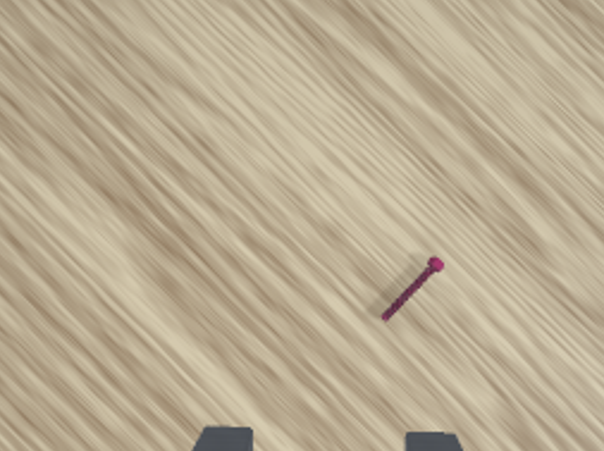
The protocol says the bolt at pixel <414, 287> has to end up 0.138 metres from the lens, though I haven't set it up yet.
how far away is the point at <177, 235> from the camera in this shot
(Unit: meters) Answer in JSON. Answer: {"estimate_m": 0.187}
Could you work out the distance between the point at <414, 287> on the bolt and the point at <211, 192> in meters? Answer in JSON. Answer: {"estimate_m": 0.072}
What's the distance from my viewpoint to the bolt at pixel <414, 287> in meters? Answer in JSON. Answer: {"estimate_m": 0.188}
